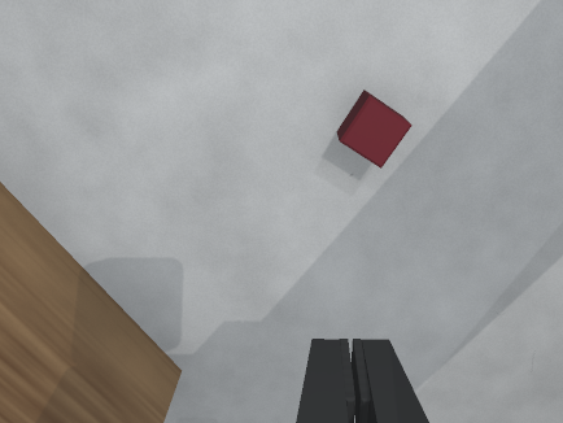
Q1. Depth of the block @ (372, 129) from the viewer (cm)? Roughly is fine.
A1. 19 cm

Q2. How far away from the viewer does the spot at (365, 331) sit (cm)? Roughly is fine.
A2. 25 cm

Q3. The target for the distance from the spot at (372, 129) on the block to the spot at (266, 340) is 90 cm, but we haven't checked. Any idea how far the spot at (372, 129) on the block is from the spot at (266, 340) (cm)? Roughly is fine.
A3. 13 cm

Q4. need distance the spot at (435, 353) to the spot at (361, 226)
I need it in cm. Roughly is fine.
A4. 9 cm

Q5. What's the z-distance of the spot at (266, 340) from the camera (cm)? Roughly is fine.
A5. 25 cm

